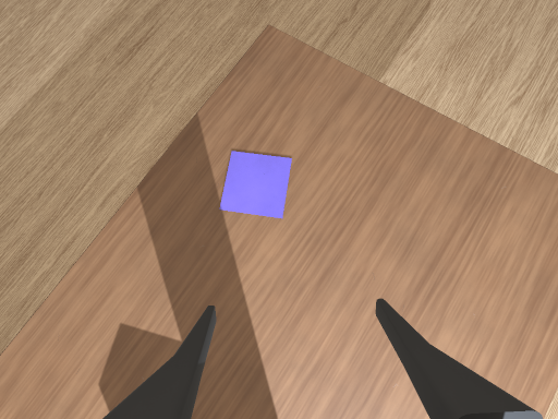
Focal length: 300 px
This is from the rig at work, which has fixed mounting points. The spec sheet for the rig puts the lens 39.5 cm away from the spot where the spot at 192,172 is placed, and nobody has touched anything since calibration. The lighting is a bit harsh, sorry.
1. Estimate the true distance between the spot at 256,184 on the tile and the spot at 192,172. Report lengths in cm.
8.7cm
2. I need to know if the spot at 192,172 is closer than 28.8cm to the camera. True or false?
False
